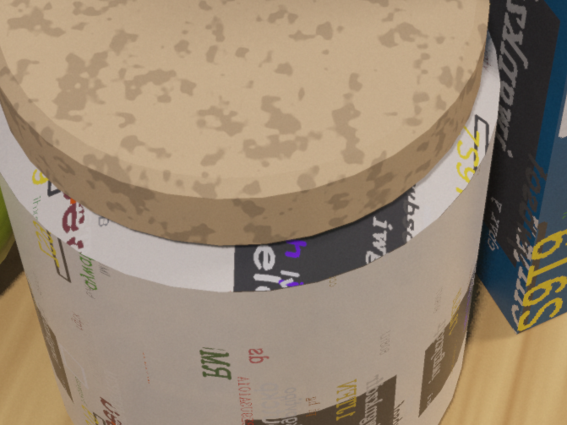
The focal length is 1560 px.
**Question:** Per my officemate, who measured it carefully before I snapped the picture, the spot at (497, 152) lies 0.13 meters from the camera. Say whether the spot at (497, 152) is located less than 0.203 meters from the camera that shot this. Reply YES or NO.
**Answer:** YES

